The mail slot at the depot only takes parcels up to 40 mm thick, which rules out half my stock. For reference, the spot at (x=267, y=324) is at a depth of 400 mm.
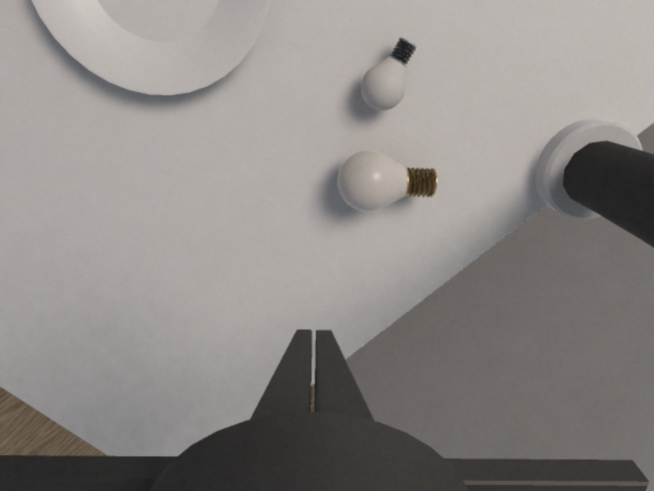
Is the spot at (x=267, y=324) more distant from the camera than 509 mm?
No.
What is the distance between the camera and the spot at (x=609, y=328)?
562 mm.
